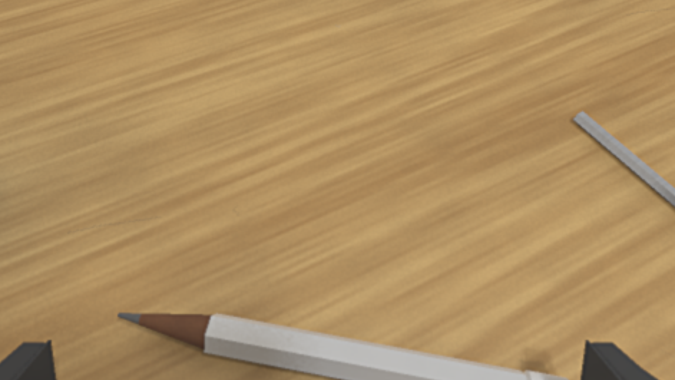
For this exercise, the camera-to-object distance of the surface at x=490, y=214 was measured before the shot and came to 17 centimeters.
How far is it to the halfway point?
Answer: 8.5 centimeters.
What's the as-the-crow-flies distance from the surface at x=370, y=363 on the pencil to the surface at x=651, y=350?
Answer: About 7.3 centimeters.
